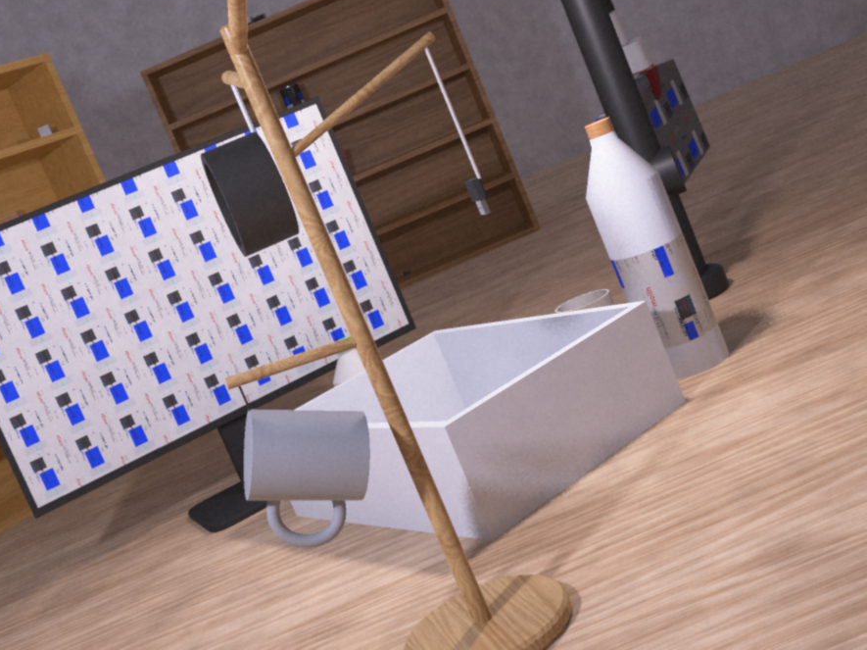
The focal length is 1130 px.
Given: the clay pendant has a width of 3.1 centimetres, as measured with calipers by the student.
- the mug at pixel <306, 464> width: 9 centimetres
